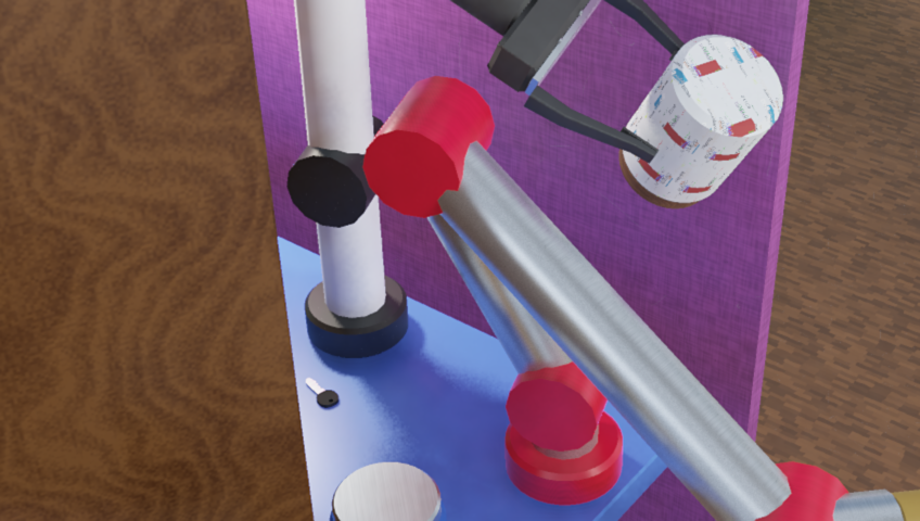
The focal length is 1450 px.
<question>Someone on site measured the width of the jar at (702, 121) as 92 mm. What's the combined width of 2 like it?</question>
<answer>184 mm</answer>
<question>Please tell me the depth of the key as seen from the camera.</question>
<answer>approximately 1385 mm</answer>
